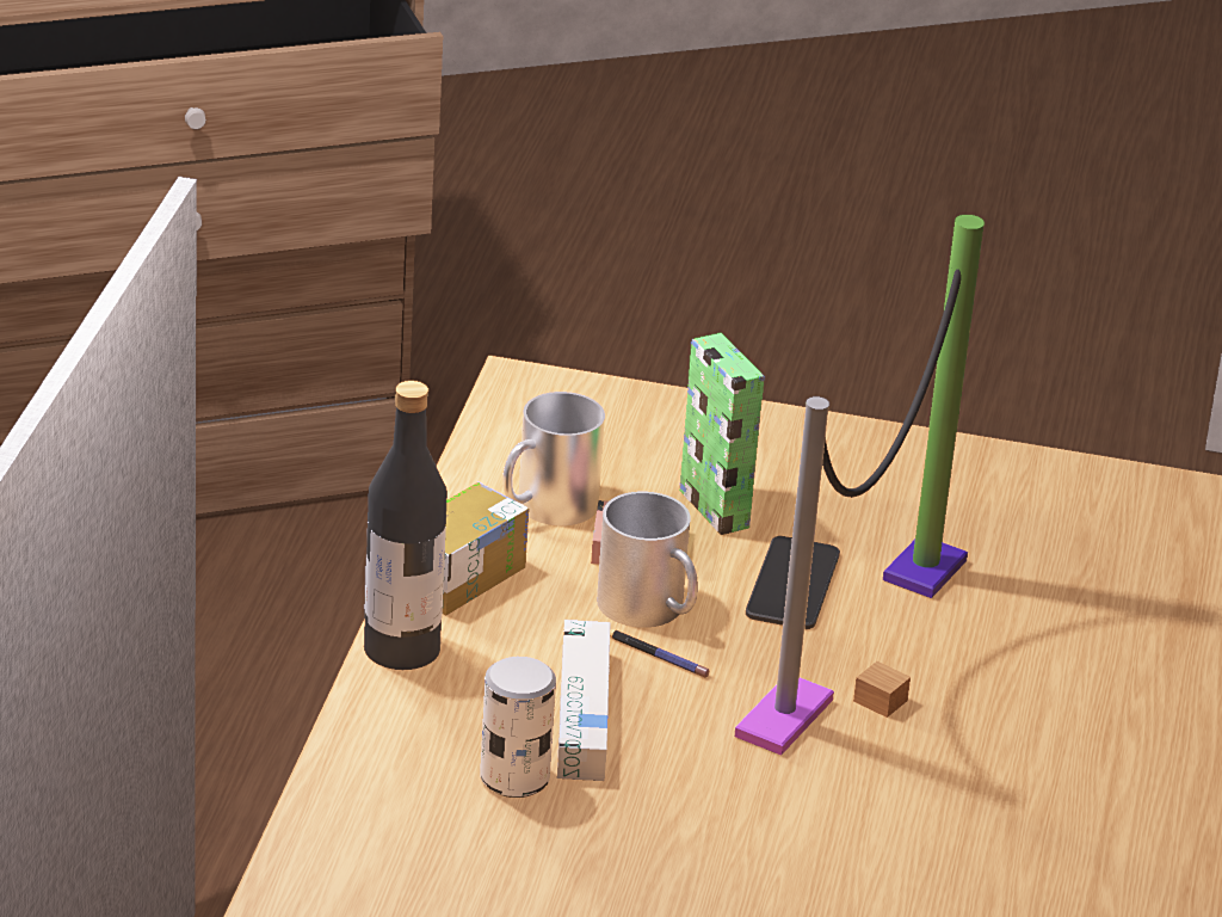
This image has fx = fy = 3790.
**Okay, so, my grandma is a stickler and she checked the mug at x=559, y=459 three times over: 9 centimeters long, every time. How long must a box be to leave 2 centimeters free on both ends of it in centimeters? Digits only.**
13

